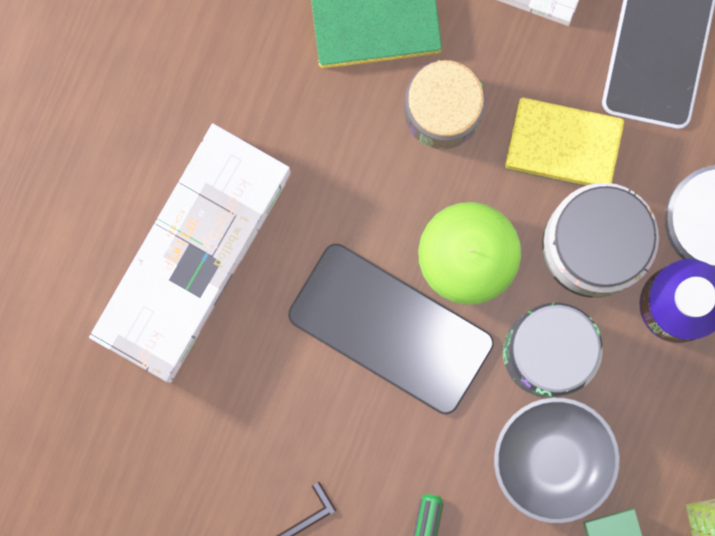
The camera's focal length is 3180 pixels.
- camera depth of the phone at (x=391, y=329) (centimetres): 257
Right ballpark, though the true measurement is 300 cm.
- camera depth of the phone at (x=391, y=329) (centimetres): 300
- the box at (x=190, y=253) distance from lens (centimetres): 293
